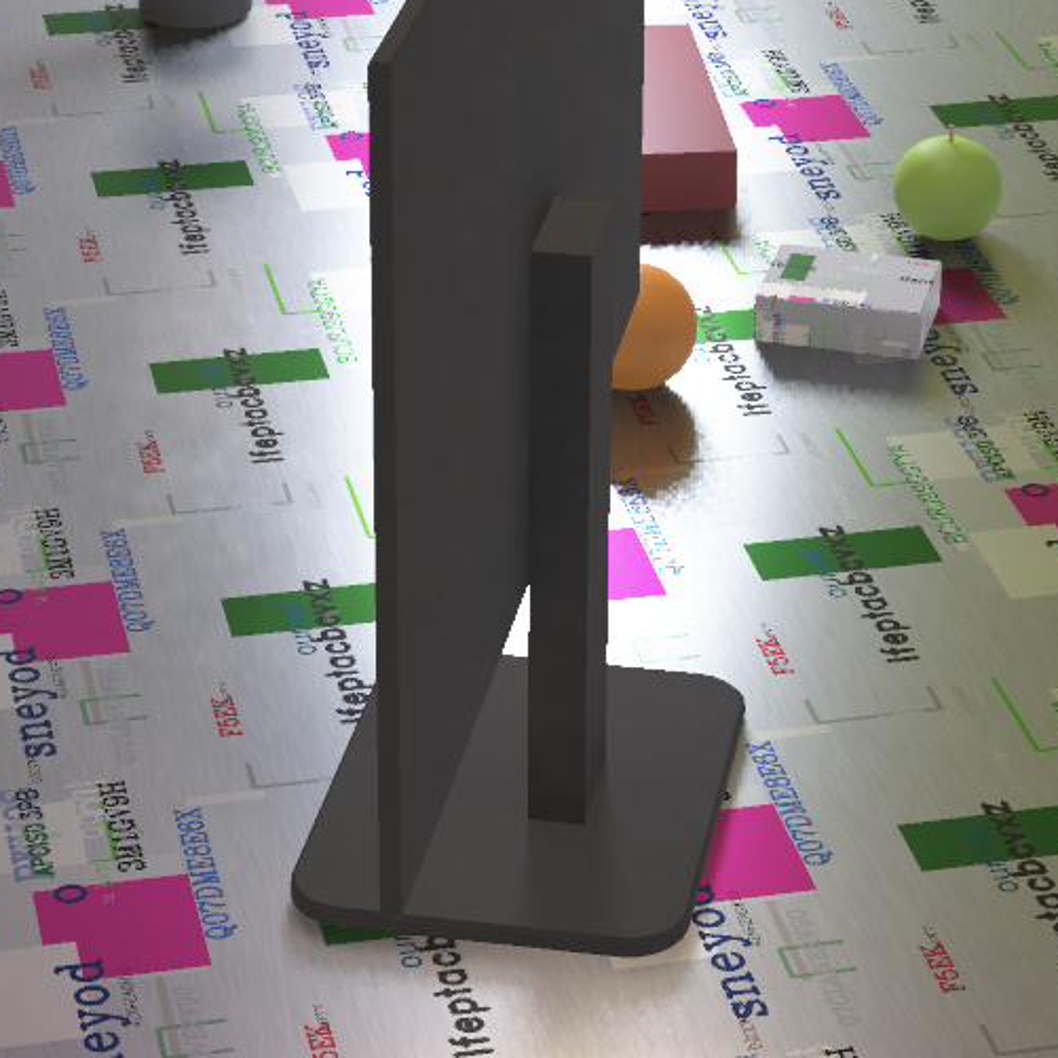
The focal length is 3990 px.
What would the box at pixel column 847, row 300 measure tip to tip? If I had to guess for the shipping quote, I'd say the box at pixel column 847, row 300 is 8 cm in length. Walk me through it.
Distance from the camera ≈ 216.0 cm
Opposite edges: (759, 291), (936, 311)
Apparent size = √((936 - 759)² + (311 - 291)²) = 178 px
True size = distance from the camera · apparent size / focal length = 216.0 · 178 / 3990 = 9.6 cm
